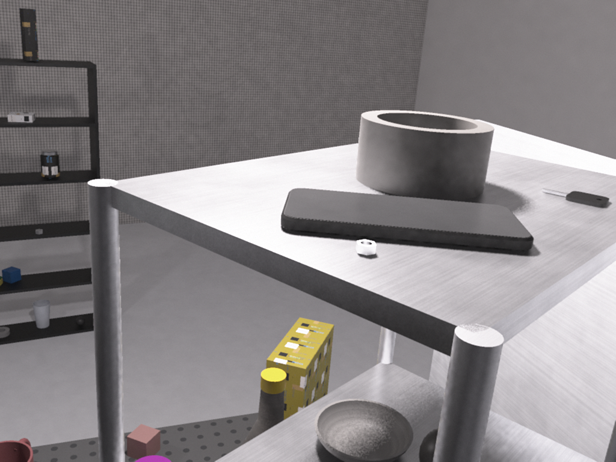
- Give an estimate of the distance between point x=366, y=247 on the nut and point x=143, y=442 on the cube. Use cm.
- 81.8 cm.
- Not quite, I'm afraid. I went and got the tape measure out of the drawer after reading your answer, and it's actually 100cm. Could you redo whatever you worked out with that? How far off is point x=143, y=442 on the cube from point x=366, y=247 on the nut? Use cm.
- 100 cm.
